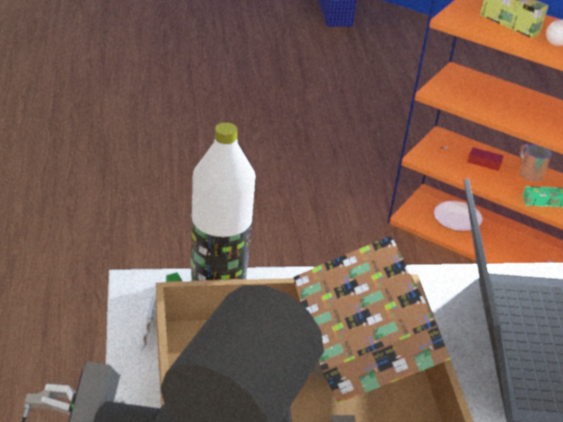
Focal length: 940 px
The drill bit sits 1.43m from the camera.
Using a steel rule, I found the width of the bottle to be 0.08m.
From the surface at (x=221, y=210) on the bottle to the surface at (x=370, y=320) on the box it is 0.25m.
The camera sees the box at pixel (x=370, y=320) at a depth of 1.16m.
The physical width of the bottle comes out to 0.08m.
